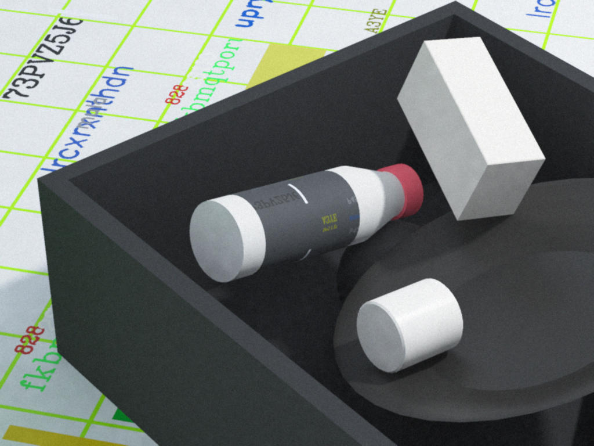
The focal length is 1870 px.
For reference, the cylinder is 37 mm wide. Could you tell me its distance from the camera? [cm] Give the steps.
Physical size = 3.7 cm (given)
Edge pixels: (395, 290), (423, 359)
Apparent size = sqrt((423 - 395)^2 + (359 - 290)^2) = 74 px
Depth = focal length * physical size / apparent size = 1870 * 3.7 / 74 = 93.5 cm
